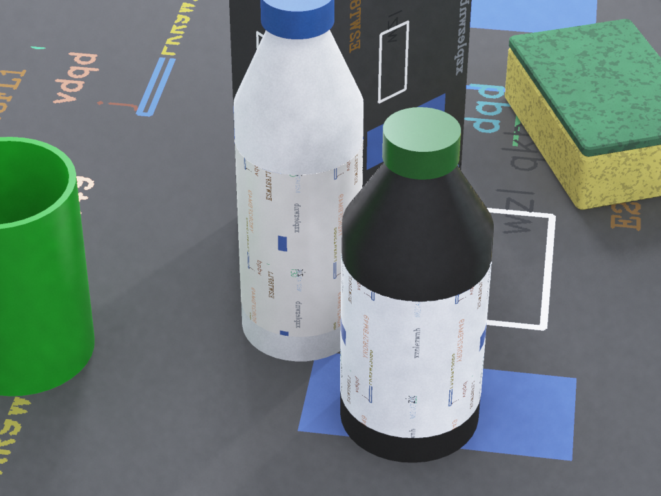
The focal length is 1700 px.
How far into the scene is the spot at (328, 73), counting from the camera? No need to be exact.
27 inches.
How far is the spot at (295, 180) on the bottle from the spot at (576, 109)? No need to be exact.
~8 inches
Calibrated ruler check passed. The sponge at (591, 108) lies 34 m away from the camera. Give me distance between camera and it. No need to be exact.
It looks closer to 34 inches, so I'd double-check that 34 m.
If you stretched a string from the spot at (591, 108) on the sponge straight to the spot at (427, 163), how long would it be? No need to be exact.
Close to 10 inches.
